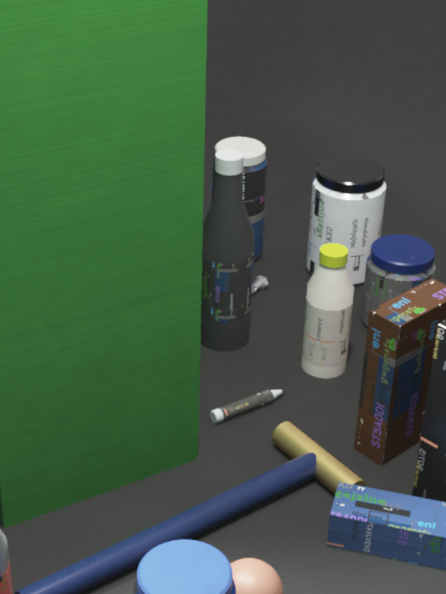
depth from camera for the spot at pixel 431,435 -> 103.2 cm
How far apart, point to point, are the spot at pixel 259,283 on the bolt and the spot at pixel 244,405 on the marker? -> 25.2 cm
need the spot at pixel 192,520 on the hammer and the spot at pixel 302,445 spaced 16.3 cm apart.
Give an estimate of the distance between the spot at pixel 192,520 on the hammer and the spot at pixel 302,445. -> 15.2 cm
